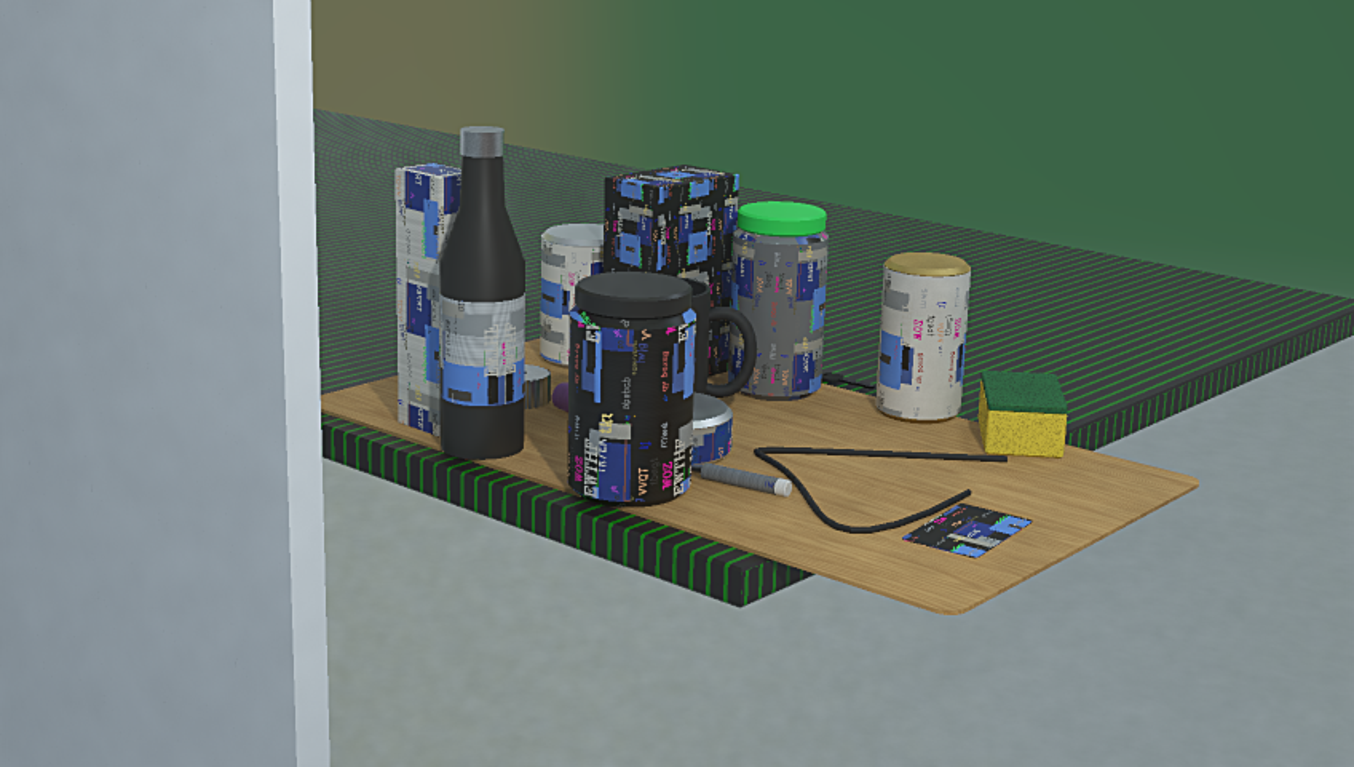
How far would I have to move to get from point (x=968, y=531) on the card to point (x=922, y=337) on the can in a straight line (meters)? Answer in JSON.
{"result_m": 0.24}
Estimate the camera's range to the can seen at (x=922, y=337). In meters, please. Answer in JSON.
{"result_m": 1.45}
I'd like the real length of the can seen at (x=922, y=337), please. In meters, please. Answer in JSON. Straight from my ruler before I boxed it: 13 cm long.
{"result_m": 0.13}
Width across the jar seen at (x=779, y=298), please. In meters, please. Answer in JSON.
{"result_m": 0.07}
